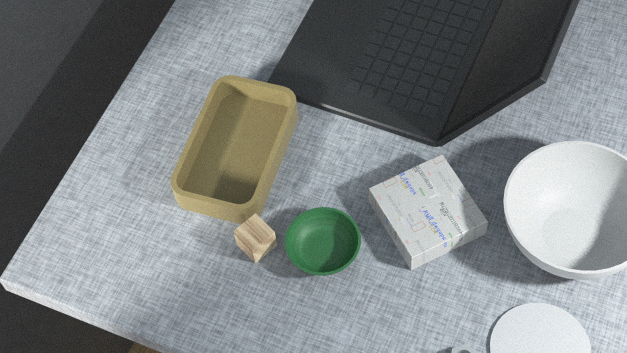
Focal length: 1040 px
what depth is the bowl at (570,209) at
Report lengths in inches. 43.7 inches
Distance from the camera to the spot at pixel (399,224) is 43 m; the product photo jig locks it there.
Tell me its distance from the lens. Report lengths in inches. About 42.8 inches, going by the photo. Is 43 m a typo?
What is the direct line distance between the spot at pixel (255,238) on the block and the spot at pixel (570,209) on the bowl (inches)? 13.3 inches
